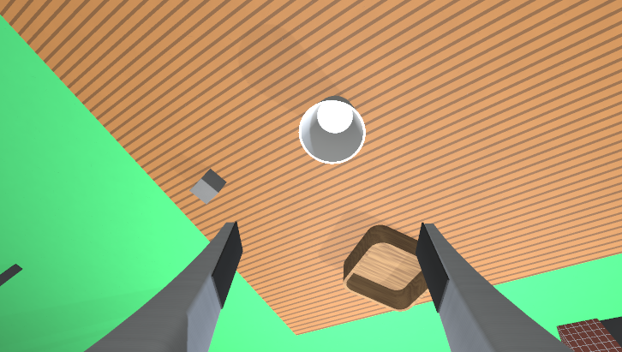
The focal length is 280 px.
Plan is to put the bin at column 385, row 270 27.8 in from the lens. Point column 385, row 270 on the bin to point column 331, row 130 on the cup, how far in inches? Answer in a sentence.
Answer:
They're about 12.9 in apart.
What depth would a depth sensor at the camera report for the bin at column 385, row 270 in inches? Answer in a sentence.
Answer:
It's about 23.3 in away.
